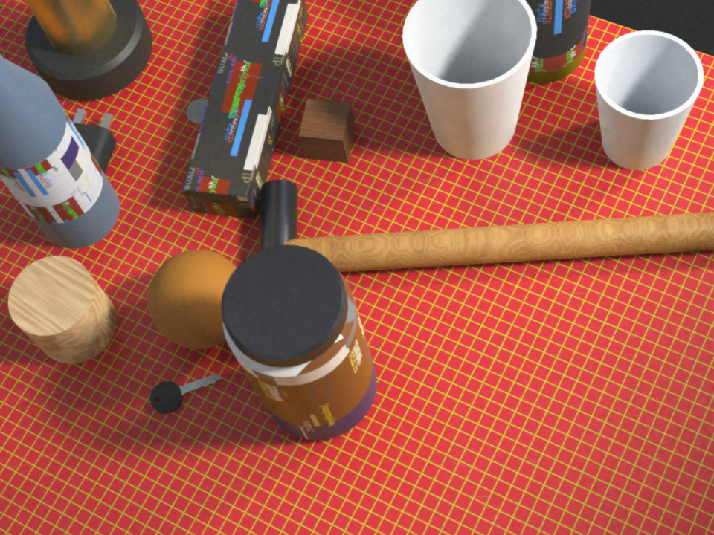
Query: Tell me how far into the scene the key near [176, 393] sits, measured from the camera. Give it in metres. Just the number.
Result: 0.791
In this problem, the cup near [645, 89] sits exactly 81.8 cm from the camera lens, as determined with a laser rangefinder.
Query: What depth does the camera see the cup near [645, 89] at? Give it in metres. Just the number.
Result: 0.818
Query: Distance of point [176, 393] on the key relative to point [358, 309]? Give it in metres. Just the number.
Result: 0.136
